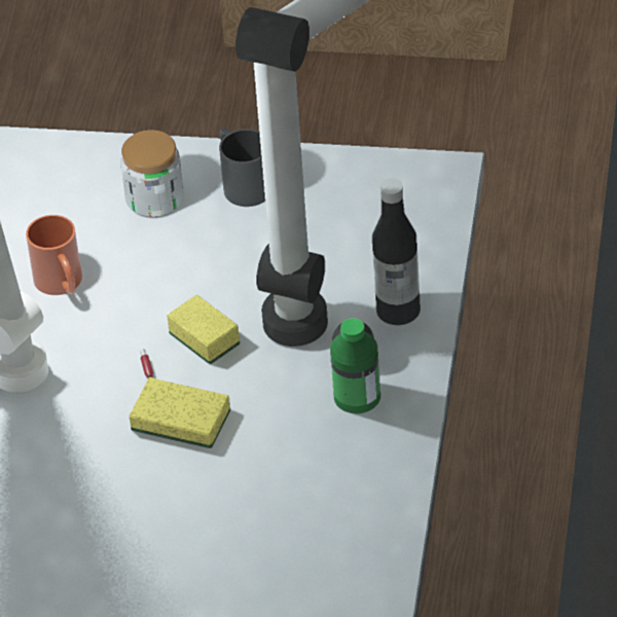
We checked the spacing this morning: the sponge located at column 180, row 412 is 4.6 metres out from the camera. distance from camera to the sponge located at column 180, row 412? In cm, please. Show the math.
Depth = 460.0 cm (from the question)
Answer: 460.0 cm
